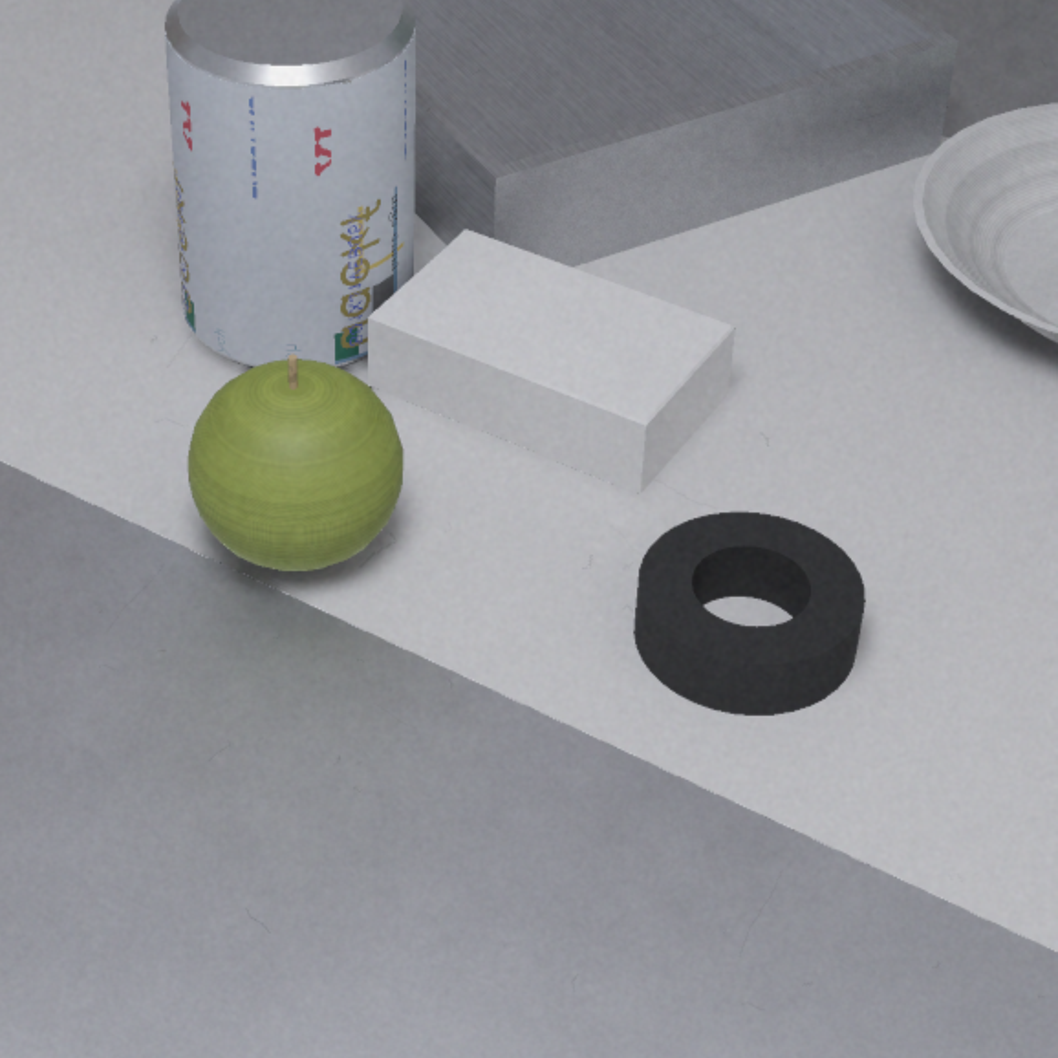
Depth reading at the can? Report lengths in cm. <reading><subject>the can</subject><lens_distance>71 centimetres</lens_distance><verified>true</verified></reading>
71 centimetres
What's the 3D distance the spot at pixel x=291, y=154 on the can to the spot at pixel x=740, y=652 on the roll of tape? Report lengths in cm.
19.6 centimetres
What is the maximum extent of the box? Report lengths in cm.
10.2 centimetres
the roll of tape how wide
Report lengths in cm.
5.9 centimetres
